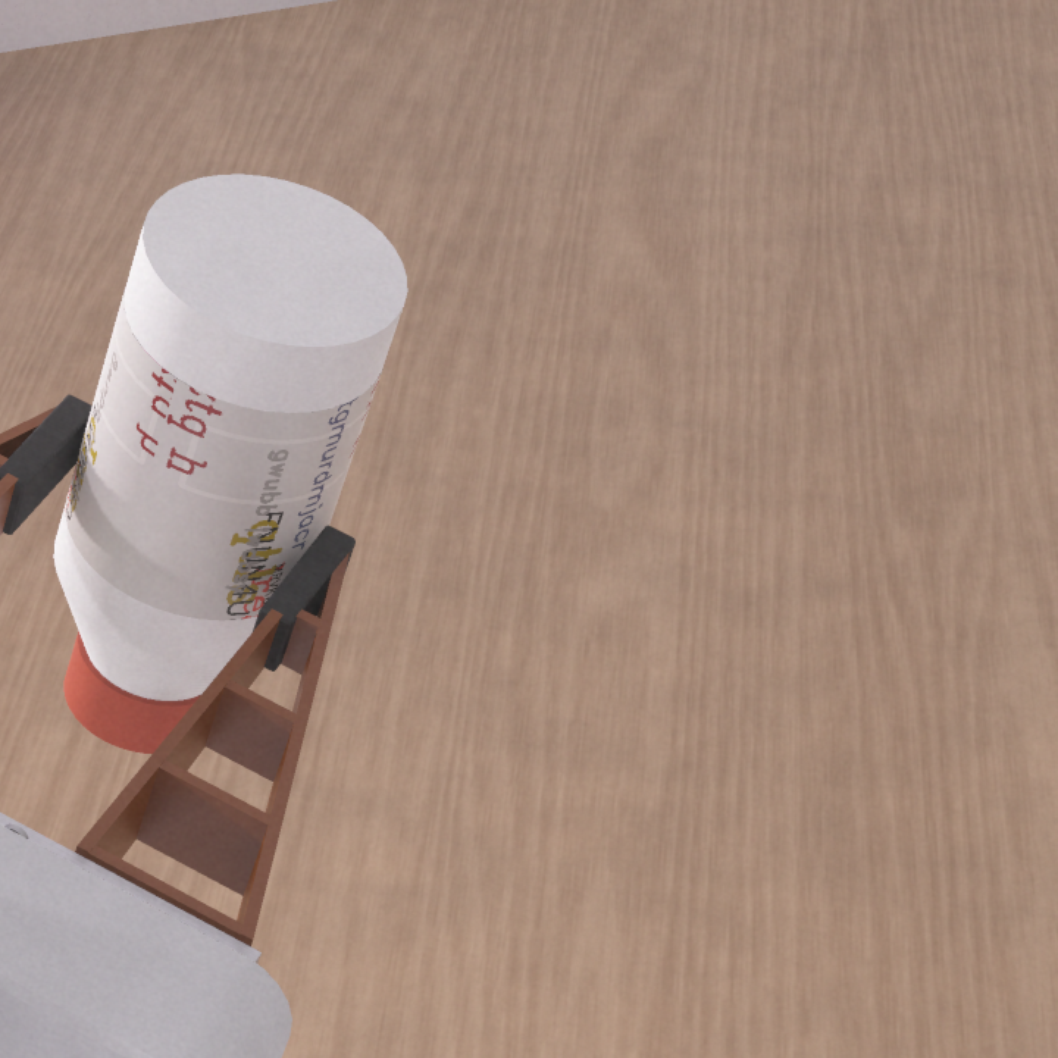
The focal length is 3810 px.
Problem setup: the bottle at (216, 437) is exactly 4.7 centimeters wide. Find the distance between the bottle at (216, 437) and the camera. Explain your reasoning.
Physical size = 4.7 cm (given)
Edges: (87, 425), (334, 507)
Size in the image = √((334 − 87)² + (507 − 425)²) = 260 px
Distance = focal length × physical size ÷ size in the image = 3810 × 4.7 ÷ 260 = 68.9 cm
